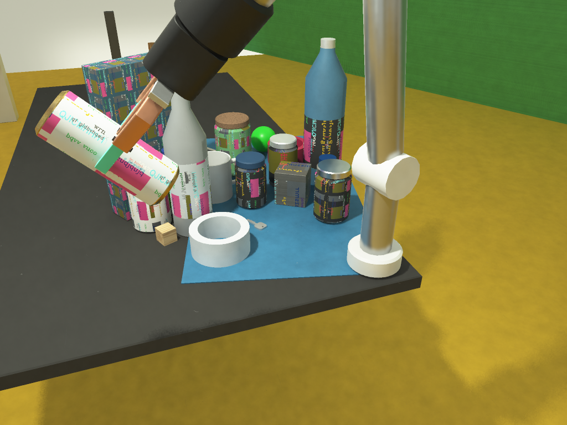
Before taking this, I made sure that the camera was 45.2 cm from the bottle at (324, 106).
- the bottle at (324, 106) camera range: 45.2 cm
